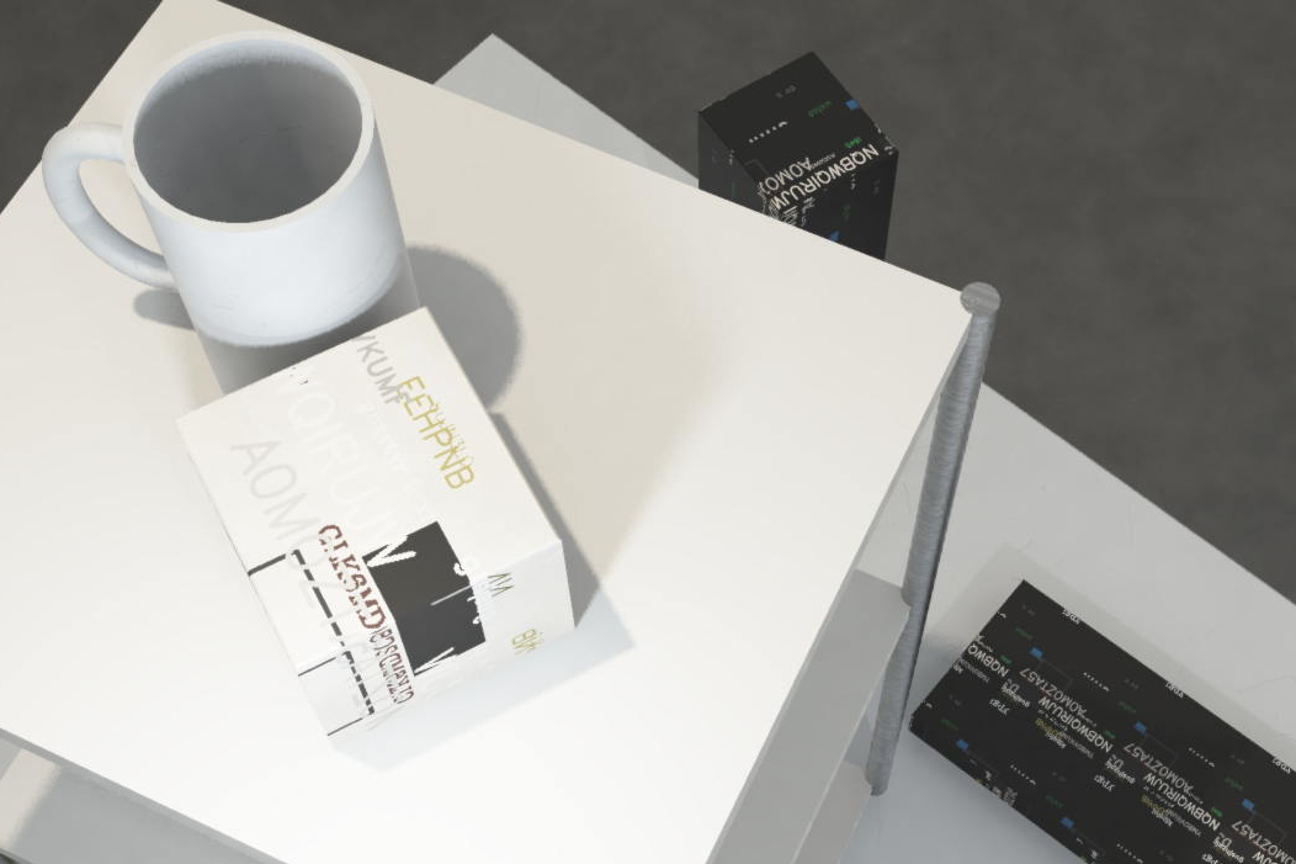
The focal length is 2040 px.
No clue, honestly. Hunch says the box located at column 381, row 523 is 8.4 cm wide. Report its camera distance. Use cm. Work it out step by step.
Physical size ≈ 7.5 cm
Opposite edges: (253, 583), (512, 455)
Size in the image = √((512 - 253)² + (583 - 455)²) = 289 px
Depth = focal length × physical size / size in the image = 2040 × 7.5 / 289 = 52.9 cm
